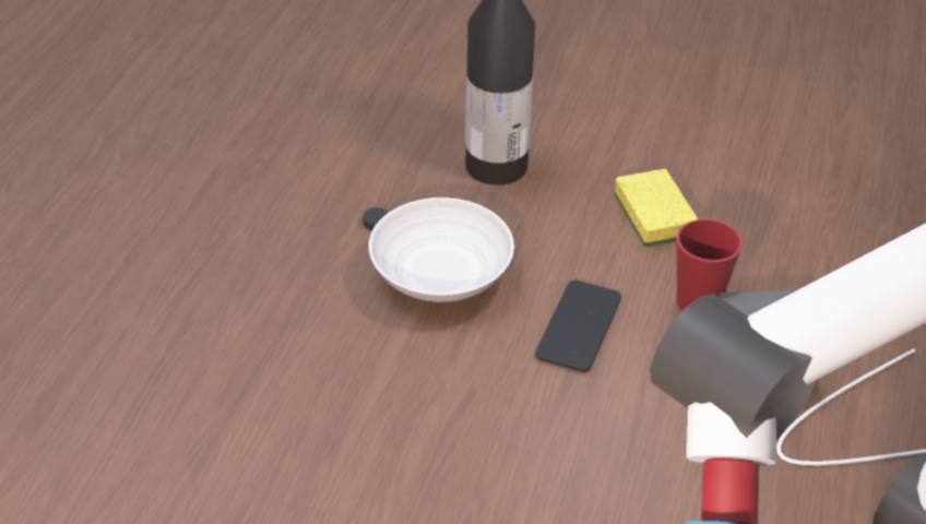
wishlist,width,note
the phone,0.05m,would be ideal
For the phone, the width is 0.07m.
